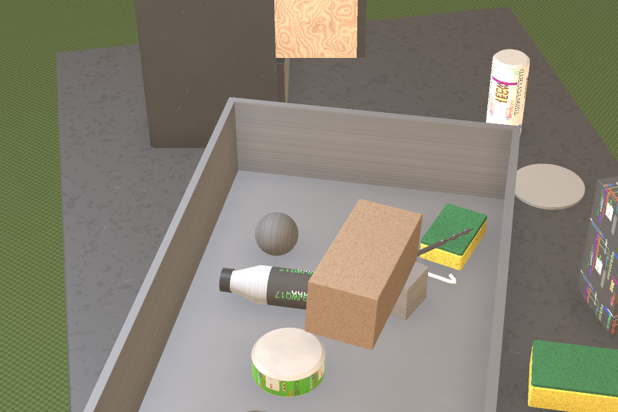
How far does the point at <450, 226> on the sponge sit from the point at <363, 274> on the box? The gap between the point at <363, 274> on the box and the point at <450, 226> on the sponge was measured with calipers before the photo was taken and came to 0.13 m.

0.13 m

